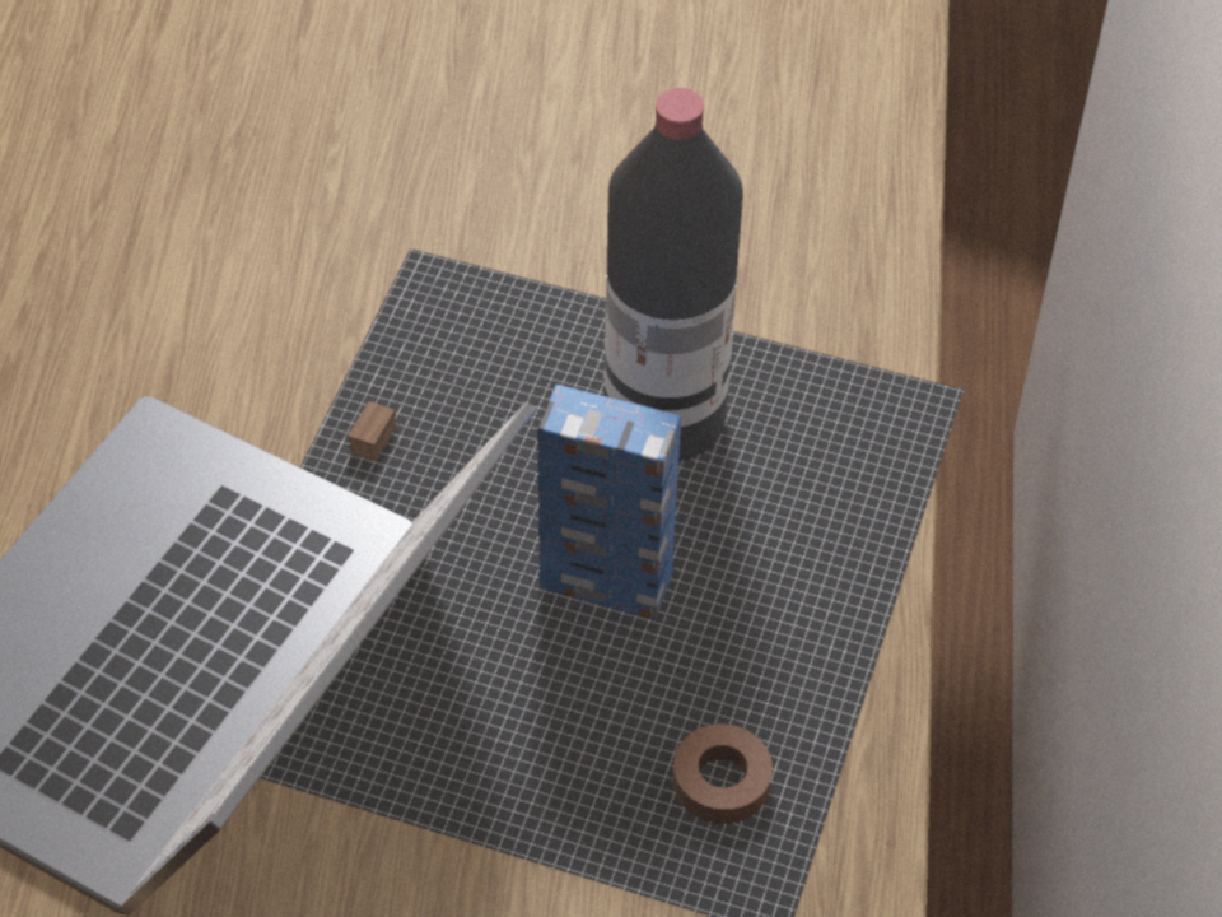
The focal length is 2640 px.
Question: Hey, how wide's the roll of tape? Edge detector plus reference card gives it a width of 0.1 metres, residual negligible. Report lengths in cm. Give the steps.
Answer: True span = 10.0 cm (as stated)
No estimate is needed, so the answer is 10.0 cm.
